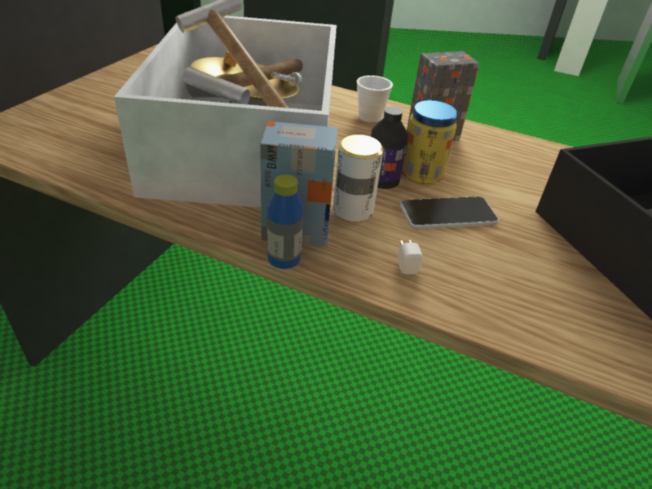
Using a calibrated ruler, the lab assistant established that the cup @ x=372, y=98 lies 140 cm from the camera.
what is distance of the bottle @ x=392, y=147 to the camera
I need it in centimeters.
113 cm
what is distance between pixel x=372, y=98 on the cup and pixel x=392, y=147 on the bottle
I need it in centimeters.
32 cm
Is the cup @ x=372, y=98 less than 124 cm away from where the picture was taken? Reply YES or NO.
NO
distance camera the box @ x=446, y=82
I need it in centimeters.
128 cm
